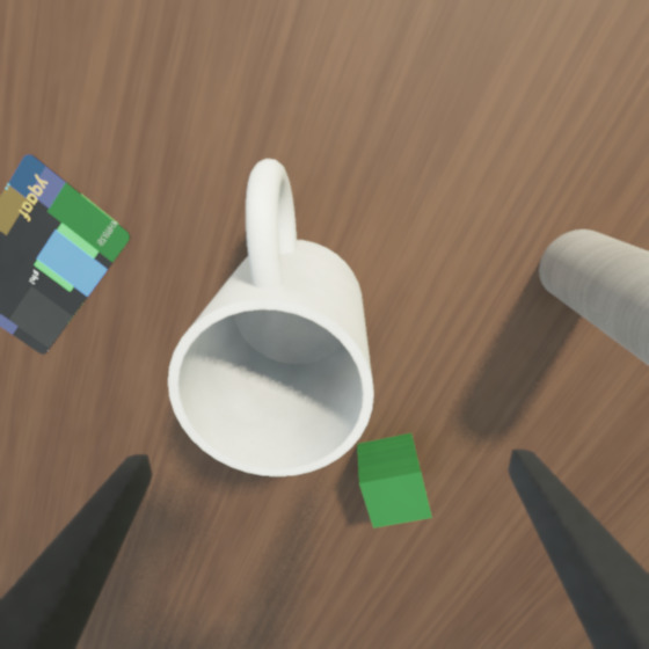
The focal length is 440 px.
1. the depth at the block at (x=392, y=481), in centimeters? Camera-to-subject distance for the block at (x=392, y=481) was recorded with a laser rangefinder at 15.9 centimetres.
15.9
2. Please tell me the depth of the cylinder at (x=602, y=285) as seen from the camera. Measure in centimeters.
11.4
